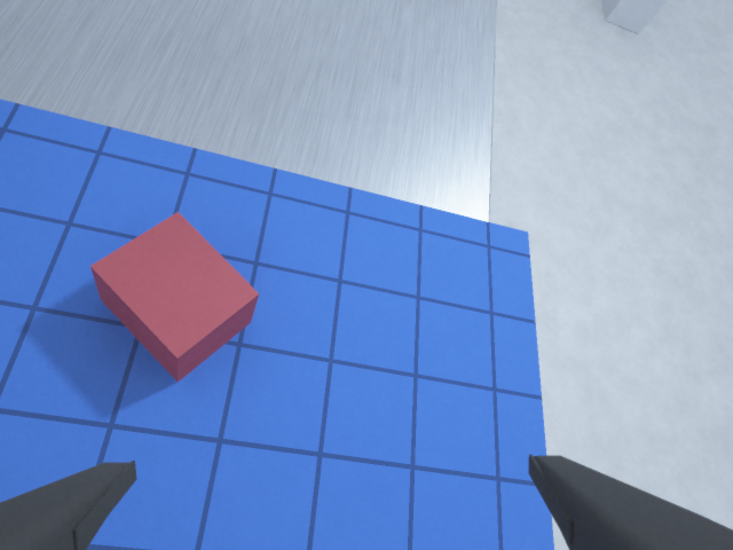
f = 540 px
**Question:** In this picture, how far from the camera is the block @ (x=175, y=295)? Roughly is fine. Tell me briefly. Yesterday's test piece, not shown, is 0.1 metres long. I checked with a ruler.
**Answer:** Roughly 0.24 metres from the viewpoint.

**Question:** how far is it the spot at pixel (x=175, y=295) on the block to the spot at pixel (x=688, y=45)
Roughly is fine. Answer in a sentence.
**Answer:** I get 2.39 metres.

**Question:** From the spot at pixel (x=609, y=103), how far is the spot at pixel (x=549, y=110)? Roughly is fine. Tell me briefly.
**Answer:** Around 0.26 metres.

